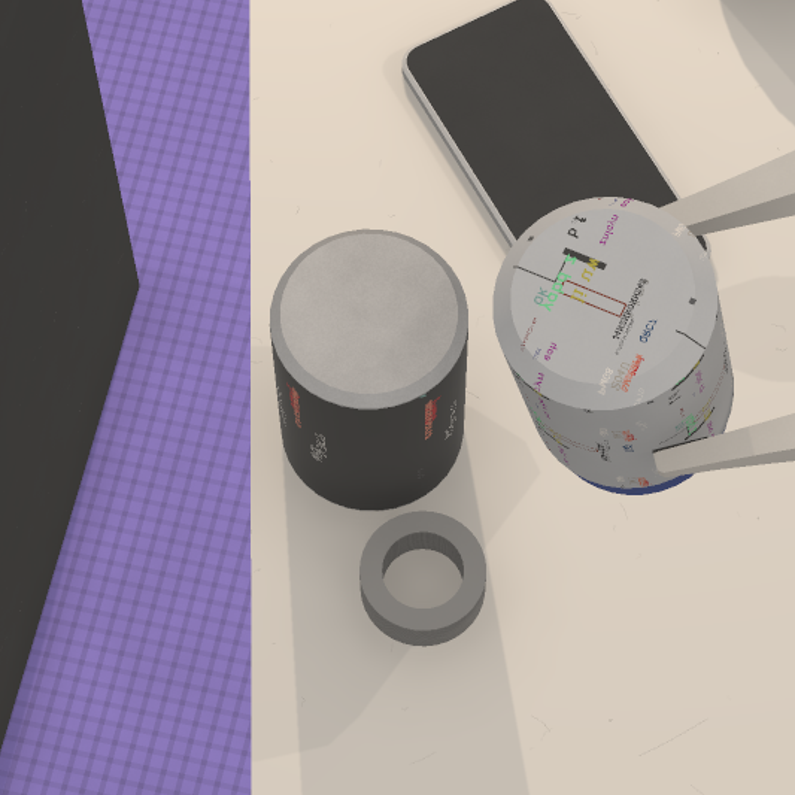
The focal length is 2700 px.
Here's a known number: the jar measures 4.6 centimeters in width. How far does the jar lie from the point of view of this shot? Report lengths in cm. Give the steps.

True span ~ 4.6 cm (given)
Edges: (510, 368), (724, 325)
Span in pixels = sqrt((724 - 510)**2 + (368 - 325)**2) = 218 px
Distance = focal length * true span / span in pixels = 2700 * 4.6 / 218 = 57.0 cm
